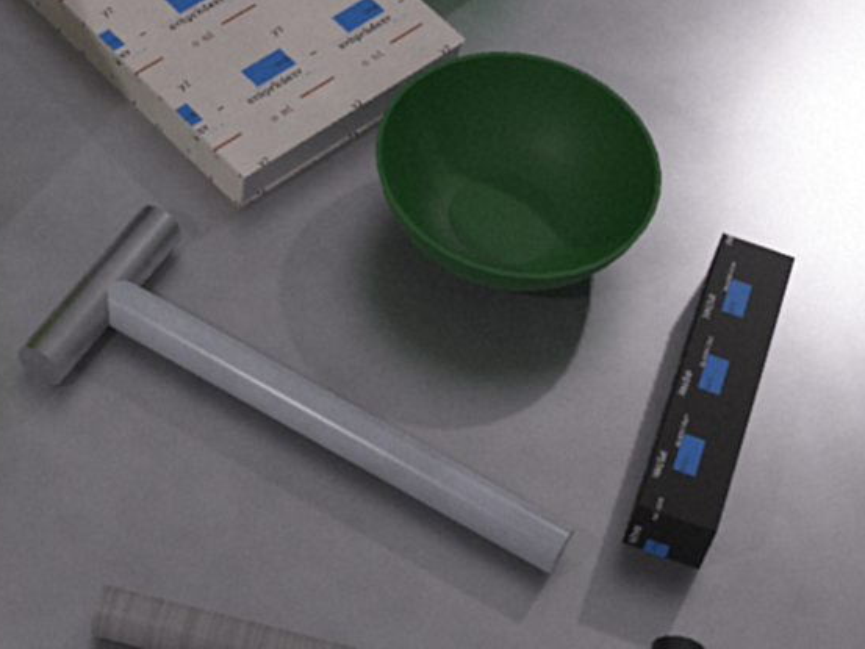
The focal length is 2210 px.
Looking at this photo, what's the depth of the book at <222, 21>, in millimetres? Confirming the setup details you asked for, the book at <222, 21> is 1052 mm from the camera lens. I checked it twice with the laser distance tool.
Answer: 1052 mm
